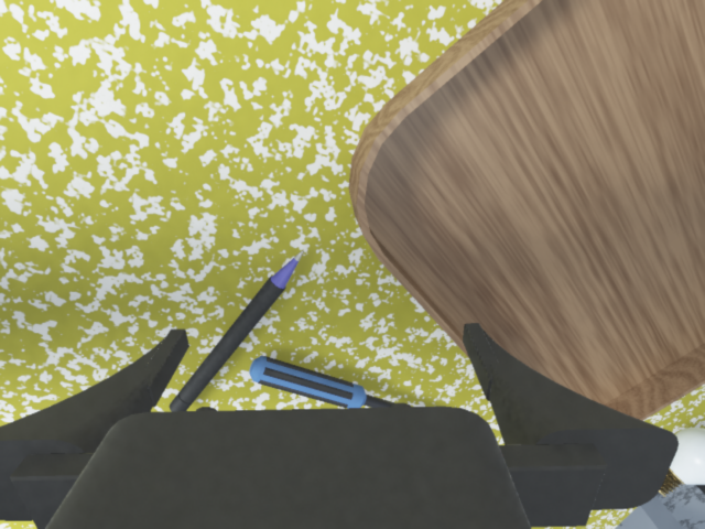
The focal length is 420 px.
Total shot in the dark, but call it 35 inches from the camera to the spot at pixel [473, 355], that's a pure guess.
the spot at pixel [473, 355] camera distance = 4.9 inches
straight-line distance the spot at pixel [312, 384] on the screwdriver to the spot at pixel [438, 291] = 3.2 inches
